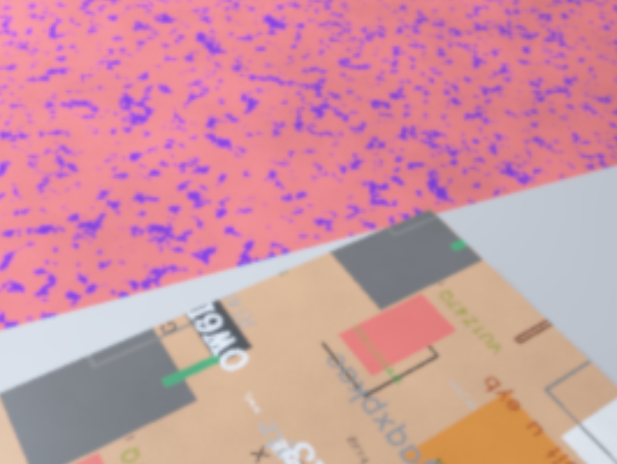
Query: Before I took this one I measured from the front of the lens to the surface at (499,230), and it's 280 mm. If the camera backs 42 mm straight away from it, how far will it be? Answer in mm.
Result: 322
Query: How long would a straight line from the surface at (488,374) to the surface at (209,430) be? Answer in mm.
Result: 95
